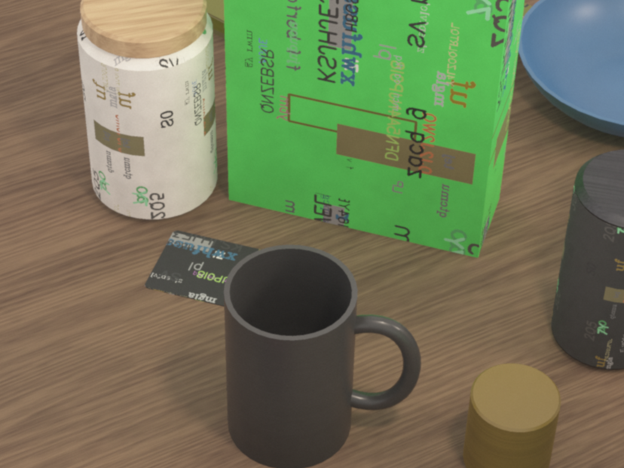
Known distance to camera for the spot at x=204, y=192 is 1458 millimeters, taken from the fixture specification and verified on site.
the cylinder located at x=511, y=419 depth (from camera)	1201 millimeters
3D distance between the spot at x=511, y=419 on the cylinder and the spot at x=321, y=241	306 millimeters
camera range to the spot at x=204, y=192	1458 millimeters
